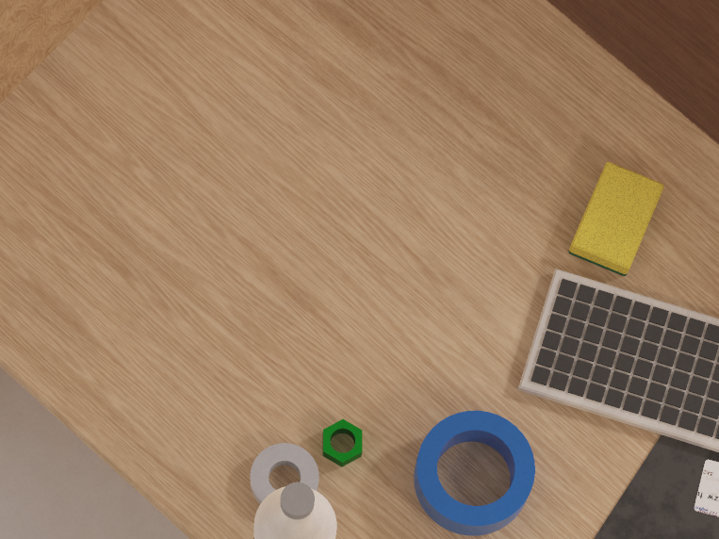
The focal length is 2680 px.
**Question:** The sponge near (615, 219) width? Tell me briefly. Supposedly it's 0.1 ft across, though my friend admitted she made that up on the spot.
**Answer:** I'd estimate 0.2 ft.

